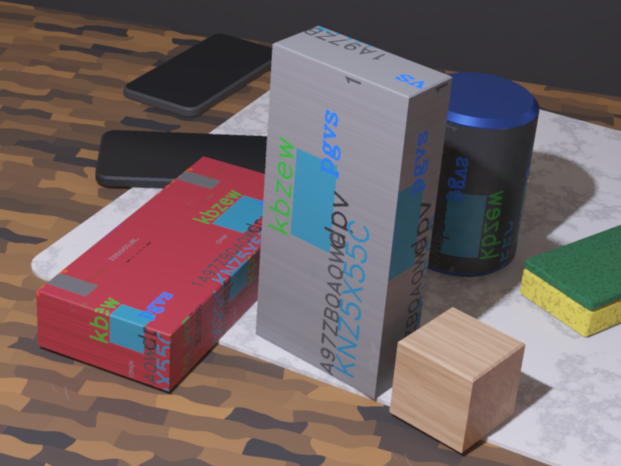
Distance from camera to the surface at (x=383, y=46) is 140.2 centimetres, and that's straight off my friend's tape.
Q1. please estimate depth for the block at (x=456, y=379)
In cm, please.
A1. 70.9 centimetres

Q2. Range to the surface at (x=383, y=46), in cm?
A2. 140.2 centimetres

